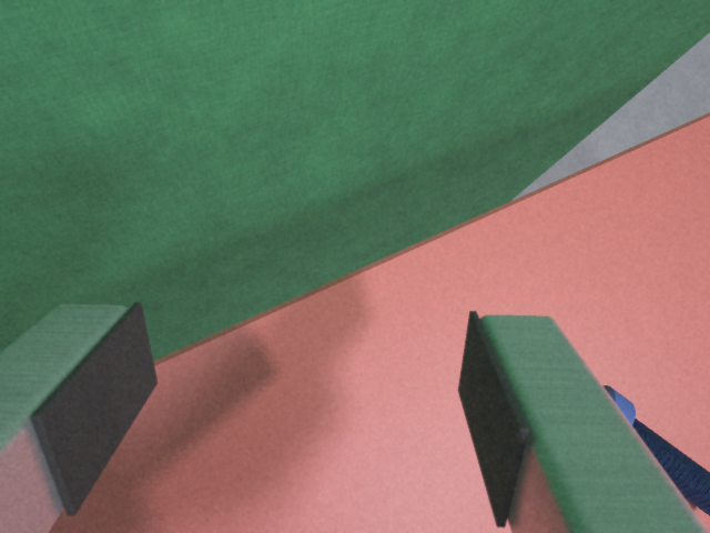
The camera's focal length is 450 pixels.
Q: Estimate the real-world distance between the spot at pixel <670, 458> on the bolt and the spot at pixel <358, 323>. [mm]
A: Approx. 108 millimeters.
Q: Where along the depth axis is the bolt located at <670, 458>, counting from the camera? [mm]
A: Approx. 143 millimeters.
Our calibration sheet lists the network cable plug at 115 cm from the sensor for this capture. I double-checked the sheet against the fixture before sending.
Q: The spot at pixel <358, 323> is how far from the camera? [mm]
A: Approx. 153 millimeters.
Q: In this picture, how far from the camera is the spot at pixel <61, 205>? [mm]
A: Approx. 331 millimeters.
